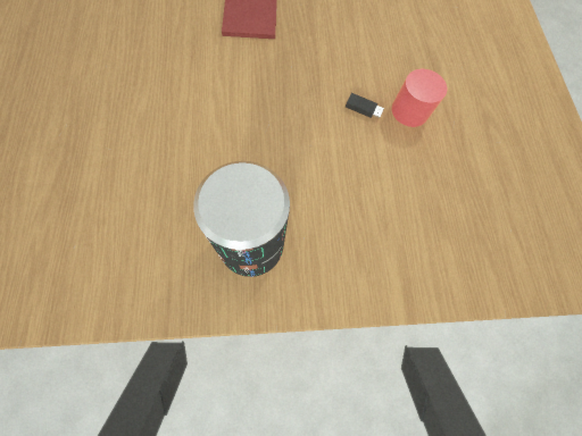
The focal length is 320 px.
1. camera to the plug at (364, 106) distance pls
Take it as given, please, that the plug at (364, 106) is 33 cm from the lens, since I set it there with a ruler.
33 cm
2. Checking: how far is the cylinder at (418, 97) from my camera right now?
roughly 30.1 cm
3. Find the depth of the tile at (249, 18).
roughly 36.5 cm
